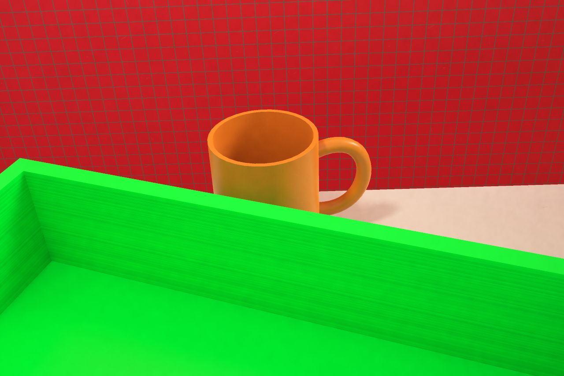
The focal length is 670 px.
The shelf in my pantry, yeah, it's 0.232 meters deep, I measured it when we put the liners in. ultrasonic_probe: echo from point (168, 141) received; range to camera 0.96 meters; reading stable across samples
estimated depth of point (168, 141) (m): 0.96
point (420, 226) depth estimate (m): 0.598
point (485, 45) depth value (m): 0.873
